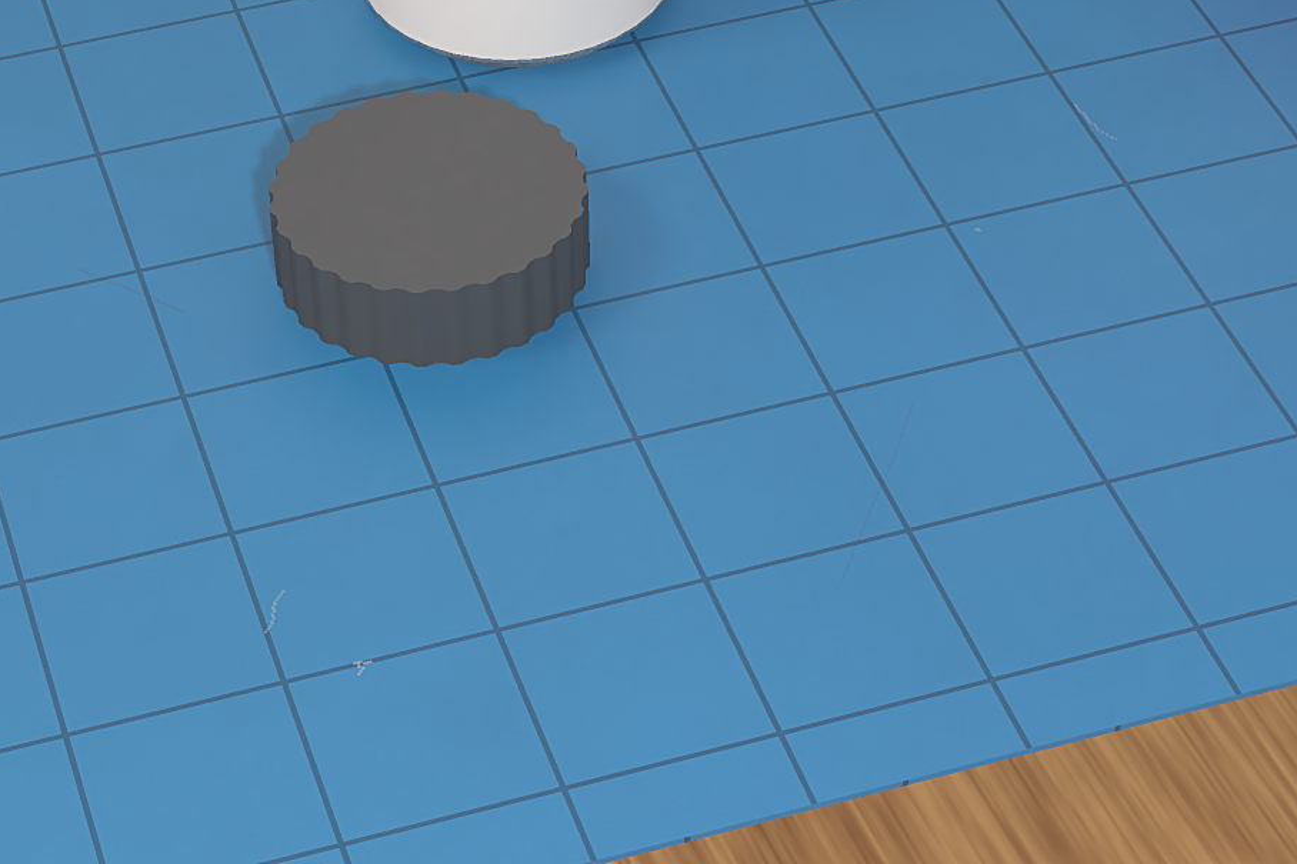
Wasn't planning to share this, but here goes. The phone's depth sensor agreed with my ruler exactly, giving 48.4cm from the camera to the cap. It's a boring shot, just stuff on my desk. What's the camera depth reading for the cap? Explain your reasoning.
Depth ≈ 48.4 cm (from the question)
No estimate is needed, so the answer is 48.4 cm.
